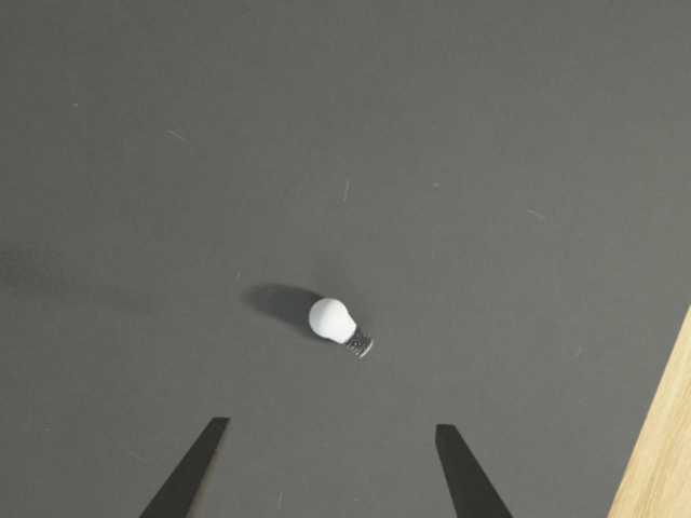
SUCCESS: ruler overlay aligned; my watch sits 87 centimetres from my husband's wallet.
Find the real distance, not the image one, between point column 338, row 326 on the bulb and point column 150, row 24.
16.7 centimetres
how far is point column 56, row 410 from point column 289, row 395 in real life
13.2 centimetres
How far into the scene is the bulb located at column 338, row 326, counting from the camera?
21.7 centimetres
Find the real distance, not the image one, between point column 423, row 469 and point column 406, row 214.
14.2 centimetres
